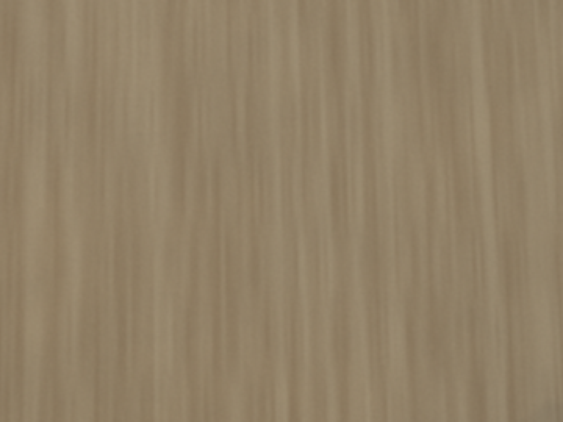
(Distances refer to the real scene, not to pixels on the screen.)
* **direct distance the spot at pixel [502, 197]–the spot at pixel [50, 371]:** 0.09 metres
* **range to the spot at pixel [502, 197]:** 0.17 metres
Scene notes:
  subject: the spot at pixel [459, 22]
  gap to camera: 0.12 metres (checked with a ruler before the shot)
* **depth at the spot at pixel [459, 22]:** 0.12 metres
